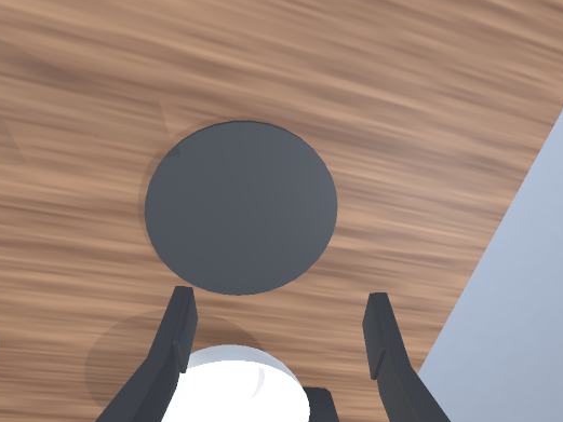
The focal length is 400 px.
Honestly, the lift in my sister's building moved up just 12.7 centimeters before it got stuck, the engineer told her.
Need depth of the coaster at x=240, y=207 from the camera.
Roughly 21.2 centimeters
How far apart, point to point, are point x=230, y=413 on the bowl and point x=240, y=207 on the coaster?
Roughly 15.7 centimeters
